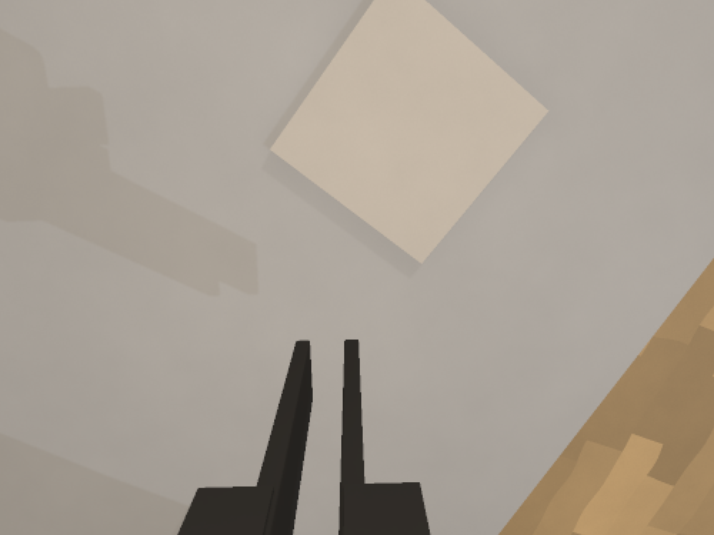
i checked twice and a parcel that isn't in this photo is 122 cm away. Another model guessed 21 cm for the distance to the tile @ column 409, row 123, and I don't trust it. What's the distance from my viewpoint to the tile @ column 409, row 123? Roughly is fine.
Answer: 19 cm
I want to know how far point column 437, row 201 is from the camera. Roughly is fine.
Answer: 20 cm
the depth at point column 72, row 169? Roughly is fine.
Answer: 20 cm
